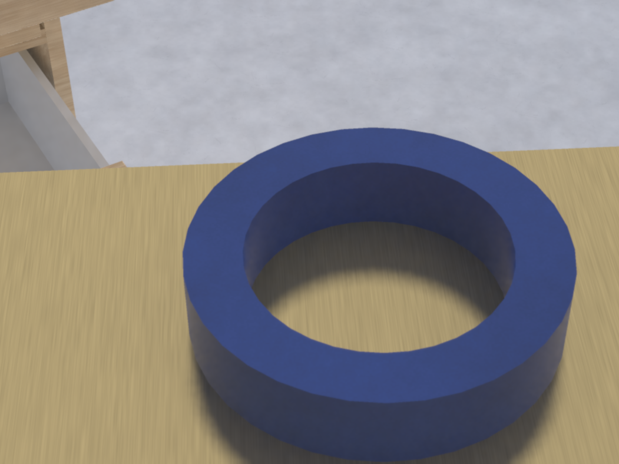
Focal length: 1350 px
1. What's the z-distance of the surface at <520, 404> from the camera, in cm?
35.9 centimetres
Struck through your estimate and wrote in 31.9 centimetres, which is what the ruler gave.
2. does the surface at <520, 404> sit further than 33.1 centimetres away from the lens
no
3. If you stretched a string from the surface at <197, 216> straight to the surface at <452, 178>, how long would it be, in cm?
6.8 centimetres
